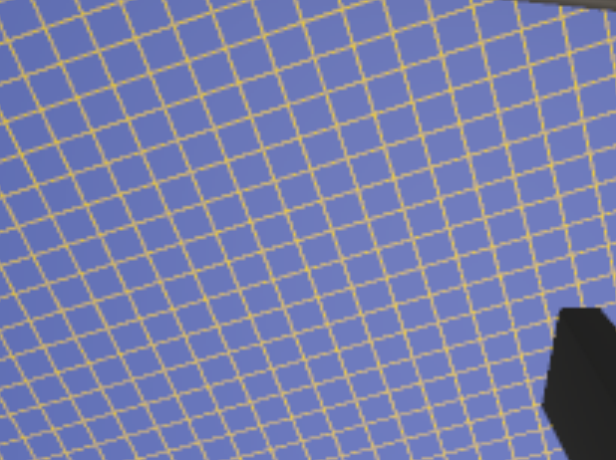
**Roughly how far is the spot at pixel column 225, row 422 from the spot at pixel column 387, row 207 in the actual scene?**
70mm

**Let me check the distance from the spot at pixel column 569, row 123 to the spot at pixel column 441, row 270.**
43mm

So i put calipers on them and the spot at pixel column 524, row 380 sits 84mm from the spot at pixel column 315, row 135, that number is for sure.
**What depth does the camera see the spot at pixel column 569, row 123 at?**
217mm

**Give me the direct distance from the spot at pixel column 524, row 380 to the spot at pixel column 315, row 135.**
84mm

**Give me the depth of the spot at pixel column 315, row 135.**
213mm

